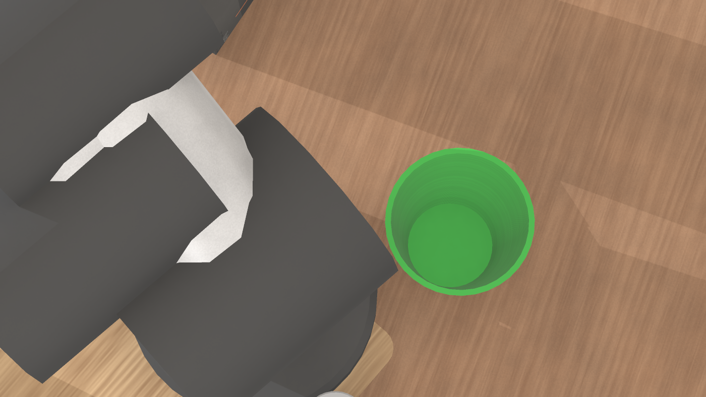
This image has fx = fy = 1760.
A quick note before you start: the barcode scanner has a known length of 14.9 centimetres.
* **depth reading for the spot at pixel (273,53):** 102.9 centimetres
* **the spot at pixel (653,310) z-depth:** 100.5 centimetres
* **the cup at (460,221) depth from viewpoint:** 100.9 centimetres
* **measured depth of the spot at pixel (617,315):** 100.5 centimetres
